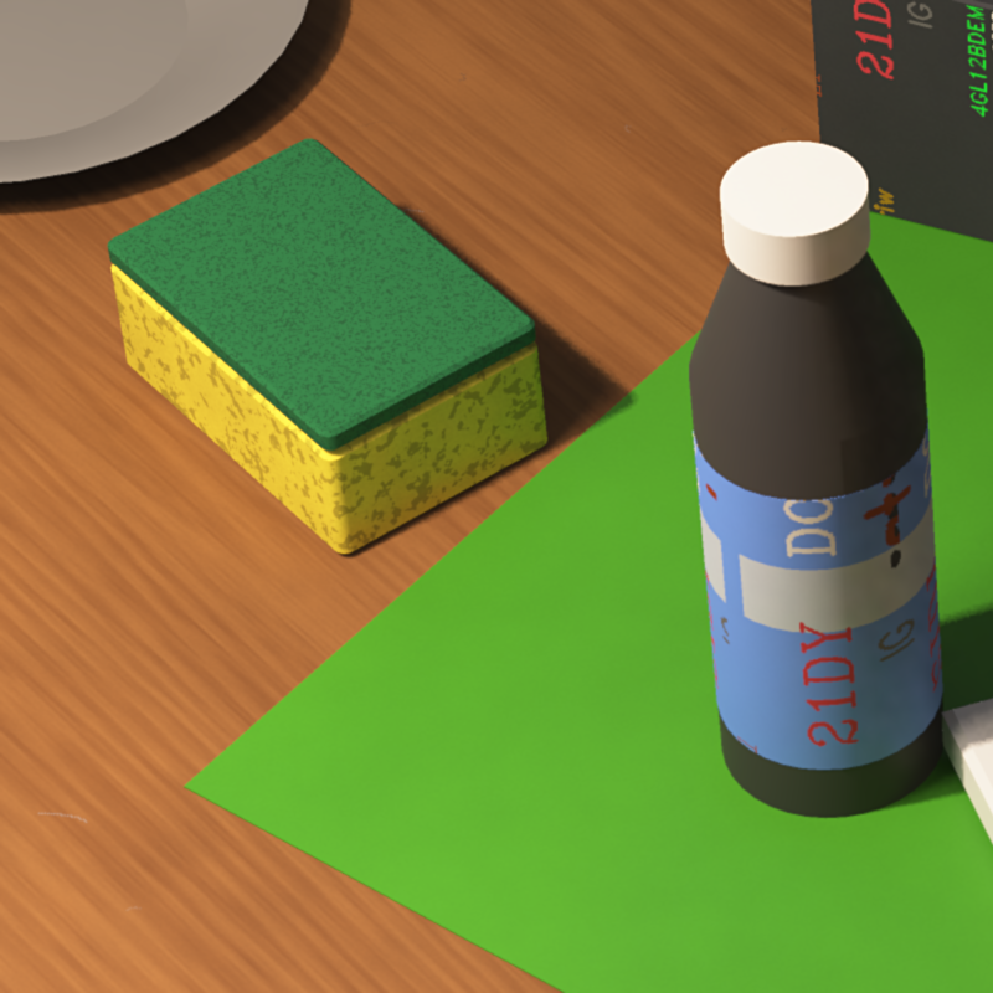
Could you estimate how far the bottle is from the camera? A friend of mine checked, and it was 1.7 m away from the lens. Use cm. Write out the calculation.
Distance = 170.0 cm (as stated)
No estimate is needed, so the answer is 170.0 cm.
